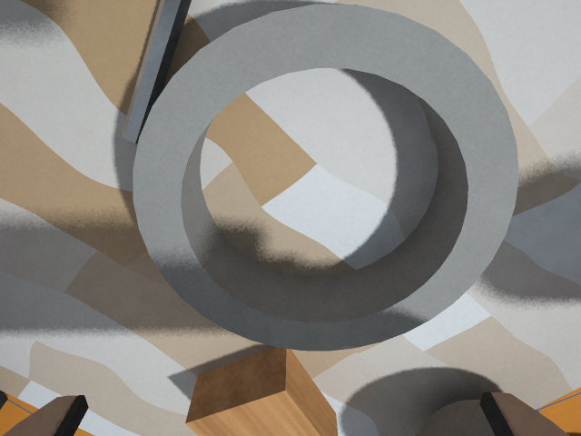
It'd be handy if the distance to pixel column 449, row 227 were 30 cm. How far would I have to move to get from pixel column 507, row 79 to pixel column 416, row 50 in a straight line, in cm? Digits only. 4.3
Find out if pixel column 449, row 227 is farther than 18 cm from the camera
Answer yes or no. no
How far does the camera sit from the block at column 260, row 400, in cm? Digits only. 14.4
